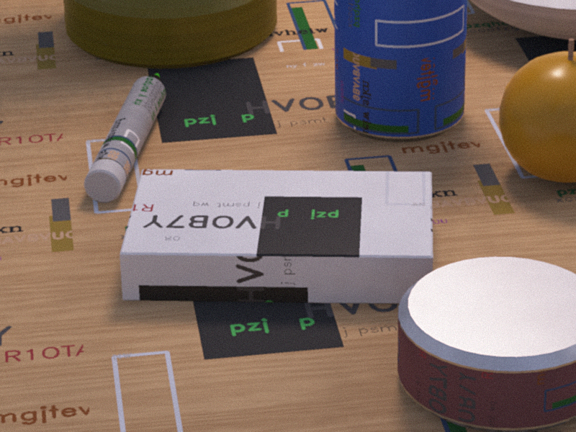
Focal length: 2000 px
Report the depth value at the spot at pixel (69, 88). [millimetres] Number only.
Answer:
1068
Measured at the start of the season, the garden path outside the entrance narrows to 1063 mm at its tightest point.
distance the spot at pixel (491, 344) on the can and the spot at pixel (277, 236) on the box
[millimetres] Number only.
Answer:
137
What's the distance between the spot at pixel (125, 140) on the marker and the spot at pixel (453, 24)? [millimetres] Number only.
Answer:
170
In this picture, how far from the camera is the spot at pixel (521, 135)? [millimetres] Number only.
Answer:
937
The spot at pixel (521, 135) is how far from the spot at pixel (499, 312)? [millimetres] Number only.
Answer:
168
